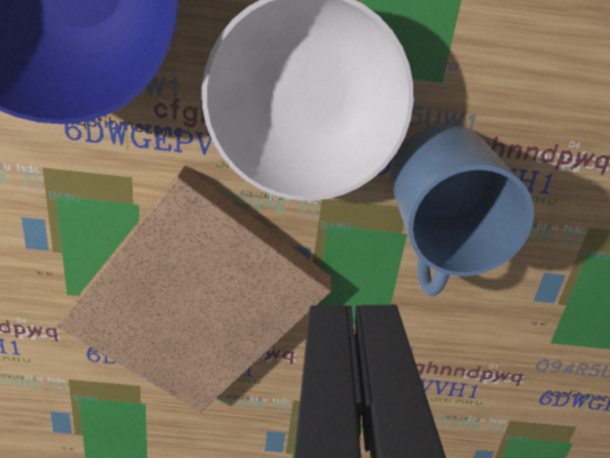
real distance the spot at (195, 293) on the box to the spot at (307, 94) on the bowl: 181 mm
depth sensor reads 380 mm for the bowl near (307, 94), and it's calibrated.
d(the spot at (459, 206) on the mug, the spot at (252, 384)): 254 mm
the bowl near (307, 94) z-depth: 380 mm
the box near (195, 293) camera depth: 432 mm
